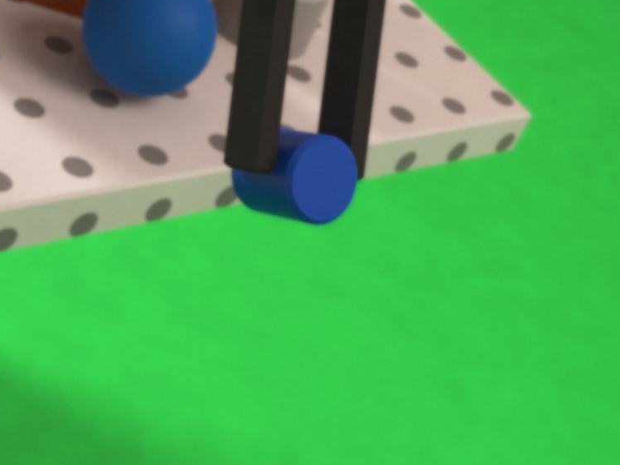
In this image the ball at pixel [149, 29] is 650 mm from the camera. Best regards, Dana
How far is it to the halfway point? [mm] 325 mm
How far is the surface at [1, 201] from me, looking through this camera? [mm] approximately 600 mm
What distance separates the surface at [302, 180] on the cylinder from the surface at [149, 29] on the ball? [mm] approximately 287 mm
